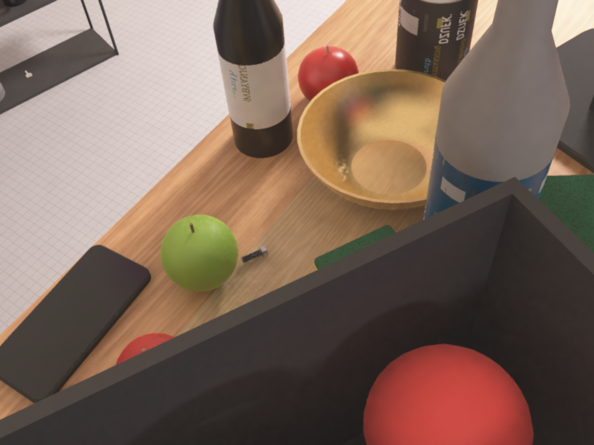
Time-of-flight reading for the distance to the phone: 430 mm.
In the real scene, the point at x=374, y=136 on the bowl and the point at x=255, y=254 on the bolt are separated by 135 mm, point to point.
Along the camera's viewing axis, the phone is 430 mm out.
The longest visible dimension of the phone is 108 mm.
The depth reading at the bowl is 505 mm.
